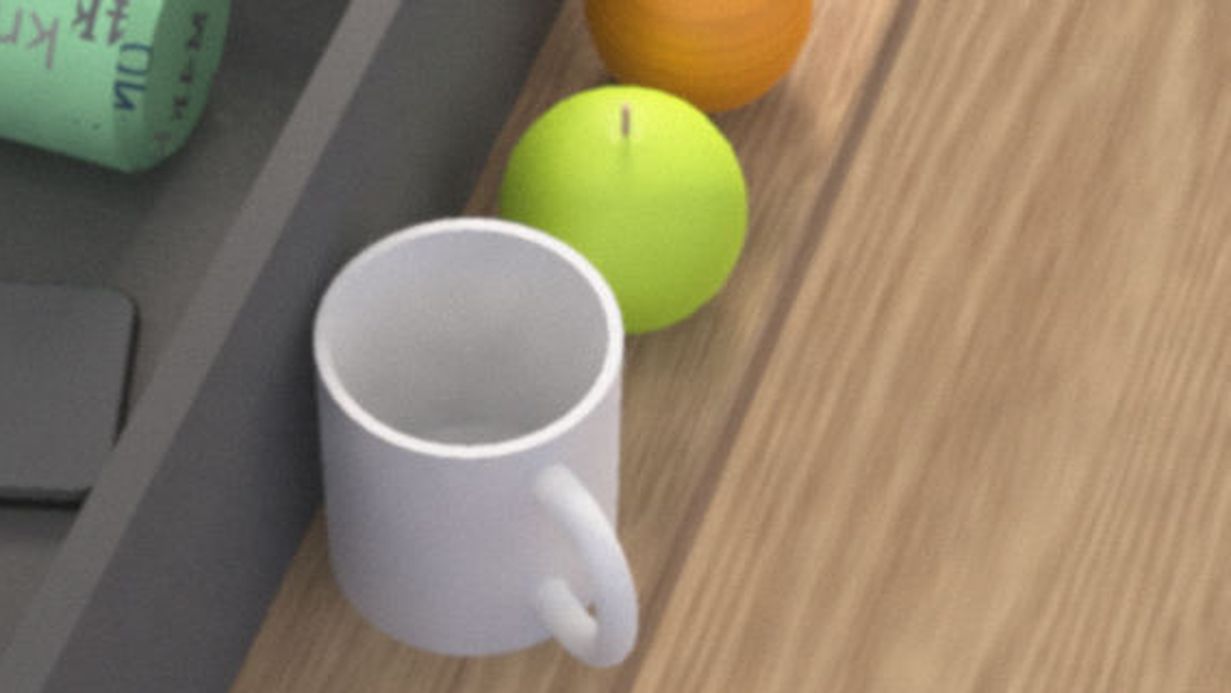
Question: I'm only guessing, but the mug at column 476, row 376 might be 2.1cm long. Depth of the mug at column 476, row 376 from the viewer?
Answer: About 98.5cm

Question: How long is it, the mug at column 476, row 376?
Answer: About 11cm

